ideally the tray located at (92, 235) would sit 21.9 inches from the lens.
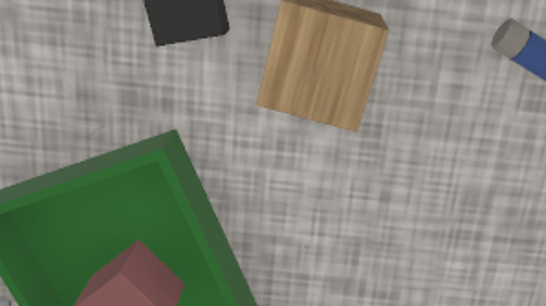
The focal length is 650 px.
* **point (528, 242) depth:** 15.3 inches
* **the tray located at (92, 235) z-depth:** 16 inches
